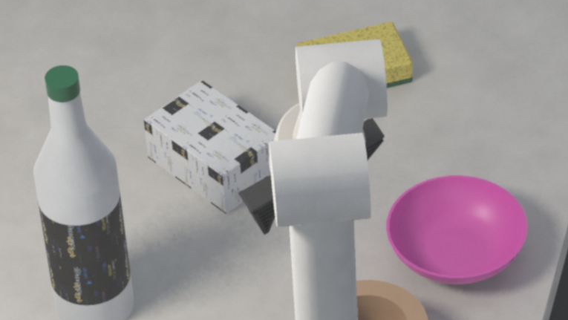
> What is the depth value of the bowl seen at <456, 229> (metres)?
It's 2.55 metres away.
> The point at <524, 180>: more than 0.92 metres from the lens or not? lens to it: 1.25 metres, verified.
Yes.
